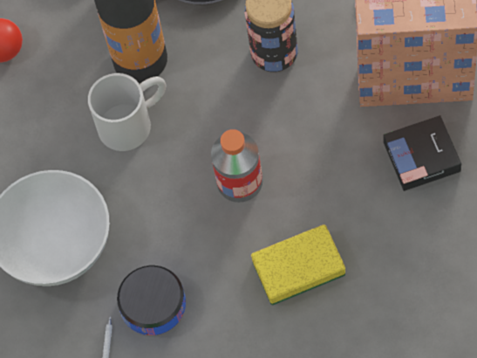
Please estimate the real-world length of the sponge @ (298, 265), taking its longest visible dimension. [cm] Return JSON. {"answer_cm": 10}
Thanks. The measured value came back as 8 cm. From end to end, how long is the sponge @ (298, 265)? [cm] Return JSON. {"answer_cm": 8}
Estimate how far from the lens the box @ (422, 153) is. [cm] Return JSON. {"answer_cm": 176}
